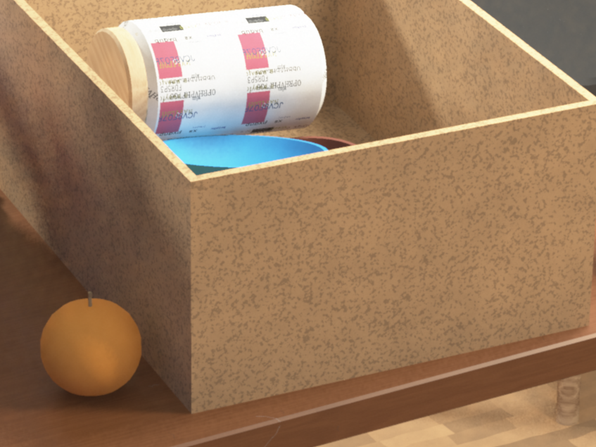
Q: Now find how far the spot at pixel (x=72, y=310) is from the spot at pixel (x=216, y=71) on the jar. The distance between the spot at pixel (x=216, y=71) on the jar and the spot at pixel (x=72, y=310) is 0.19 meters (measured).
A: 0.19 meters
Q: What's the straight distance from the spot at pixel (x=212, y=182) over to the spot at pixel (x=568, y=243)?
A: around 0.23 meters
